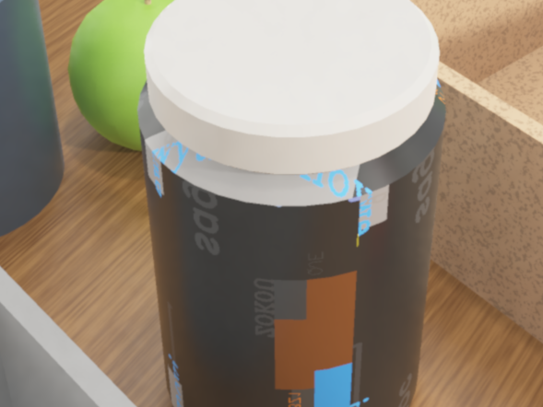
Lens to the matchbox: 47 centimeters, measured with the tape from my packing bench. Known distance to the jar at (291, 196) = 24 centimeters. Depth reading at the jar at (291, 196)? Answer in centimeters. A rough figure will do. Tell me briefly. 24 centimeters from the camera.
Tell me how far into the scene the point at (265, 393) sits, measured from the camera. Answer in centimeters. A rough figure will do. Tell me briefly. 28 centimeters from the camera.
